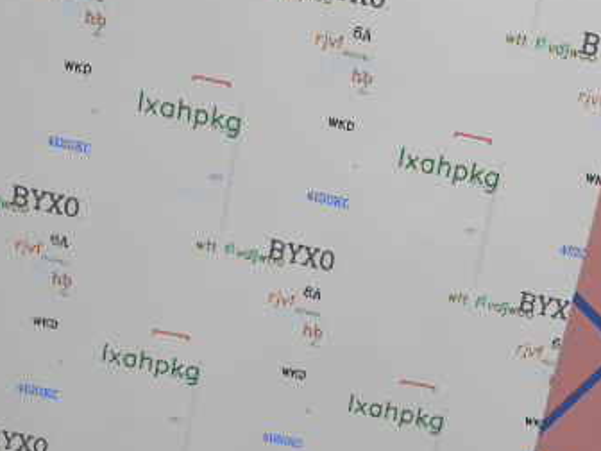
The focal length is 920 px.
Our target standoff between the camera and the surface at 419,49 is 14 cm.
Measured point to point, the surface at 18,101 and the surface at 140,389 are 8.5 cm apart.
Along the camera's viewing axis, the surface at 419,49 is 24.4 cm out.
